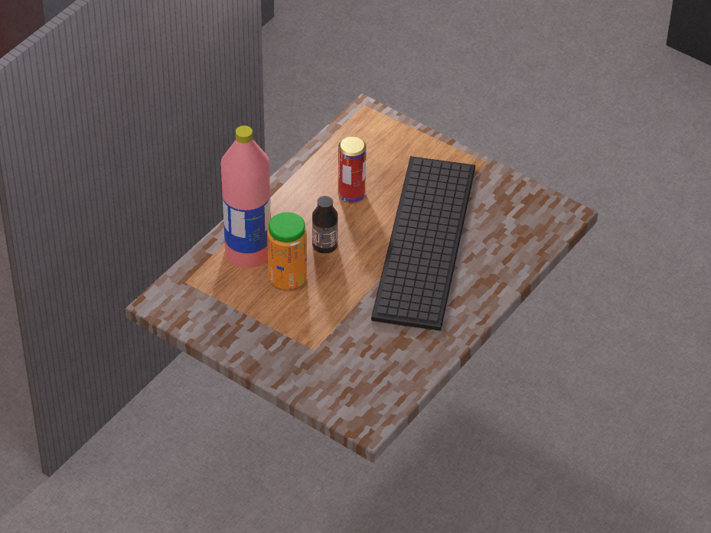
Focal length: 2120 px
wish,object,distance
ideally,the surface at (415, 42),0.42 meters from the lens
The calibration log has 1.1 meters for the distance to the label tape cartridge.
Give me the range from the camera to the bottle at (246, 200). 3.85 meters
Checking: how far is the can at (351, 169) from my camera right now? 4.03 meters
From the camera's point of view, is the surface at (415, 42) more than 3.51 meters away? Yes
